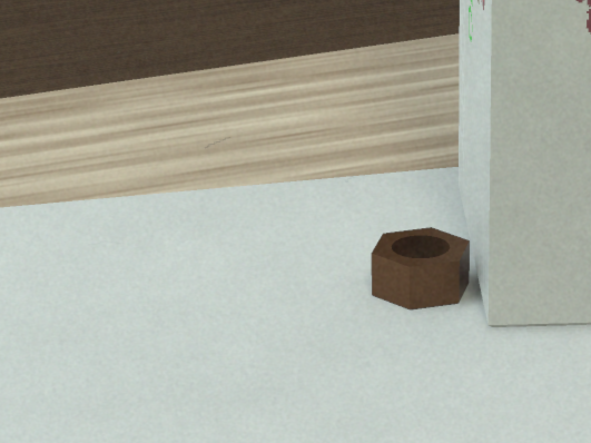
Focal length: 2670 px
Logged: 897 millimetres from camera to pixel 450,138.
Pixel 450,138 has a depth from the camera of 897 millimetres.
